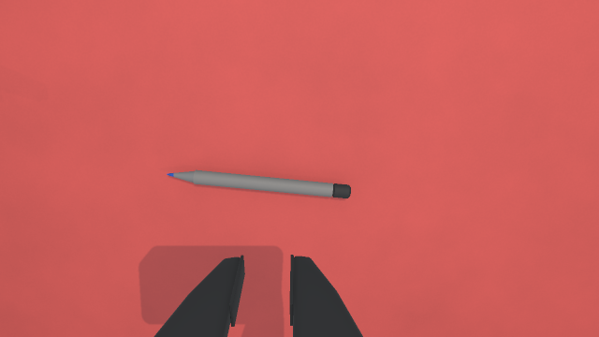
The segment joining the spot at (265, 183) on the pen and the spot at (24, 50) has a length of 12.5 cm.
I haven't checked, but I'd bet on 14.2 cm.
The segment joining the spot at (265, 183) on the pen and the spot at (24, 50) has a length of 12.5 cm.
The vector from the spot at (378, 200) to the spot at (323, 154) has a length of 3.8 cm.
